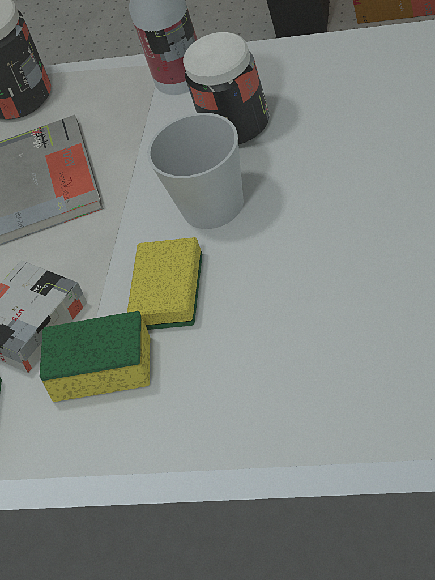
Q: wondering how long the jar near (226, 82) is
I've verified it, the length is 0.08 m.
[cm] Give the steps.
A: Real span = 8.0 cm (given)
So the length is 8.0 cm.
